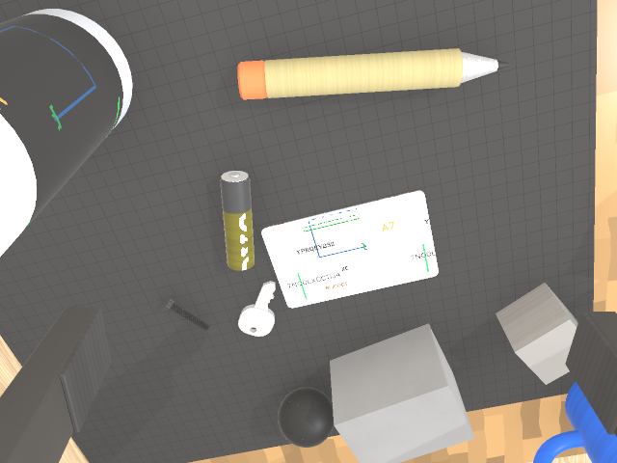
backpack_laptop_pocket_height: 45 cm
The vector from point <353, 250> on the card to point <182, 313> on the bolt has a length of 10 cm.
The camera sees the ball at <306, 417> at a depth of 31 cm.
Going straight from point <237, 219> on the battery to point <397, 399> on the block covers 12 cm.
